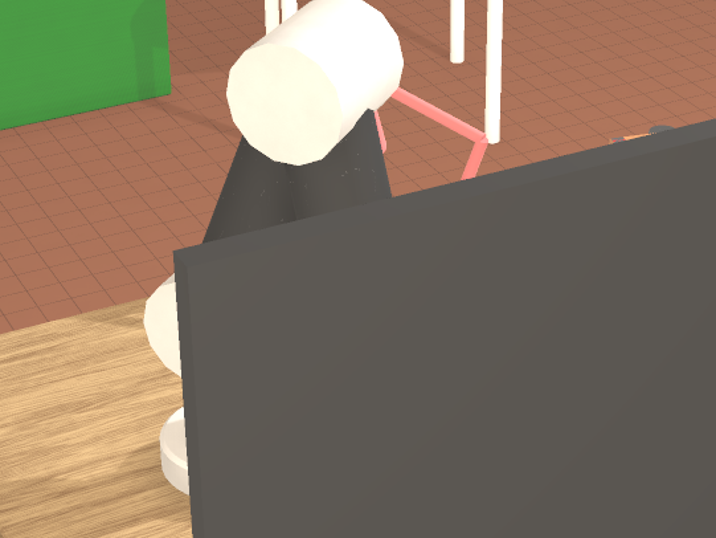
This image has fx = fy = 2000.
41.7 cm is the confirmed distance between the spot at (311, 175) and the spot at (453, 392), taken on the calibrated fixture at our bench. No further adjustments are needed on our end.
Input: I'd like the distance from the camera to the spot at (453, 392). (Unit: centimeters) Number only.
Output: 115.5
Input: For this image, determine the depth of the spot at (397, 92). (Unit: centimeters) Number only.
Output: 197.2
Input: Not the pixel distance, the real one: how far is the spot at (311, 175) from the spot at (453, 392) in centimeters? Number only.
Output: 41.7
